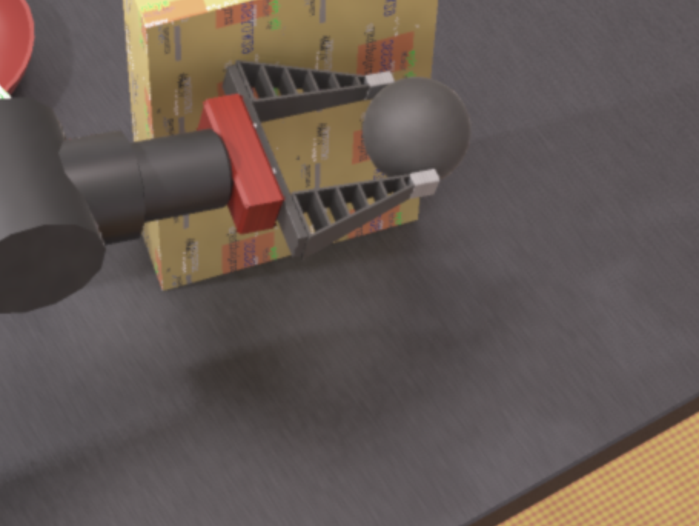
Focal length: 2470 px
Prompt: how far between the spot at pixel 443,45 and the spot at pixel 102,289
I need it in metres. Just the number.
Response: 0.32

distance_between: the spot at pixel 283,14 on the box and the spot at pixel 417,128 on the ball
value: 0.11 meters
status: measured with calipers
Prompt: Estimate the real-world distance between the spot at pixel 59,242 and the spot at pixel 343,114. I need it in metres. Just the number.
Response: 0.29

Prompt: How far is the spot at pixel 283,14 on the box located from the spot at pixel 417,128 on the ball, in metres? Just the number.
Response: 0.11

